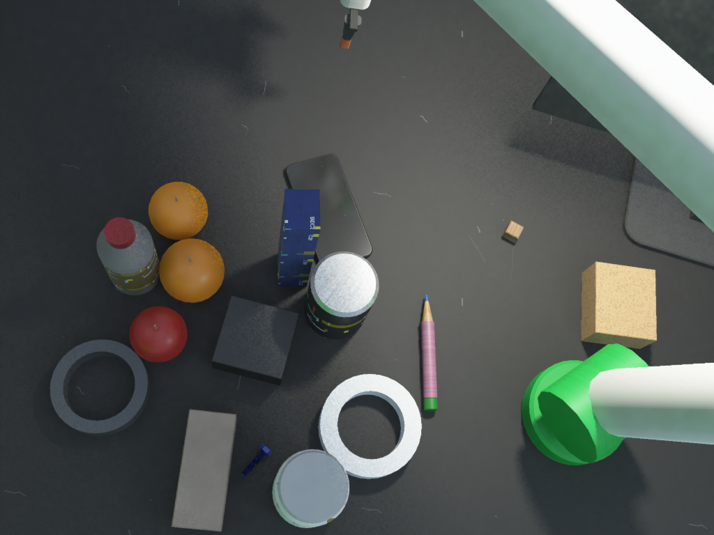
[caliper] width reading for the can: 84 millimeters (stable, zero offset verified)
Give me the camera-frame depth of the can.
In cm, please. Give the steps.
Real size = 8.4 cm (given)
Edge pixels: (309, 285), (371, 306)
Size in pixels = sqrt((371 - 309)**2 + (306 - 285)**2) = 65 px
Focal length ~ 830 px
Distance from the camera = focal length * real size / size in pixels = 830 * 8.4 / 65 = 107.3 cm
